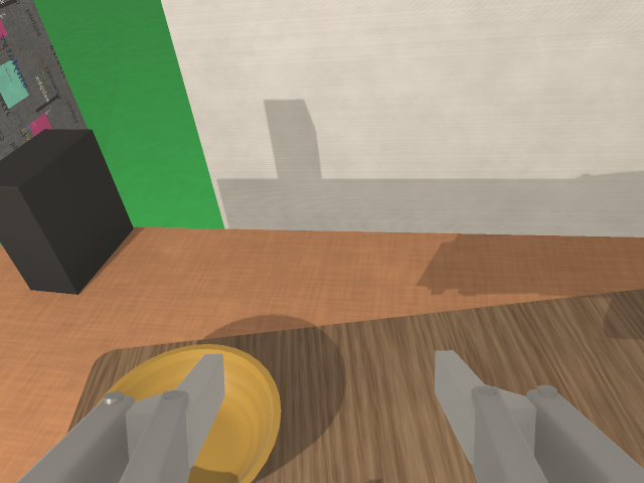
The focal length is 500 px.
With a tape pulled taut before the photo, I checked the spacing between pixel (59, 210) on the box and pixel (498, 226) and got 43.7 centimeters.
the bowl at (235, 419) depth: 17 centimeters.
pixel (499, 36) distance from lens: 41.9 centimeters.
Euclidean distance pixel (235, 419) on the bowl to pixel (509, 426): 11.2 centimeters.
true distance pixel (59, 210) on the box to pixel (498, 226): 43.7 centimeters.
